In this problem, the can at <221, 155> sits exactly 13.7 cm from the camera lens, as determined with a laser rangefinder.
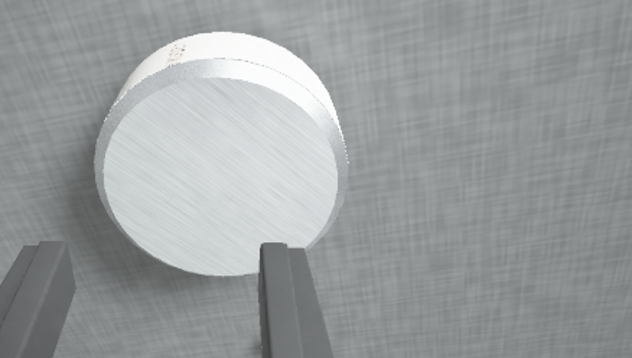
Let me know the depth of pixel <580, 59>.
16.5 cm
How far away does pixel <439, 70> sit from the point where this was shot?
16.2 cm
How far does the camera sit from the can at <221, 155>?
13.7 cm
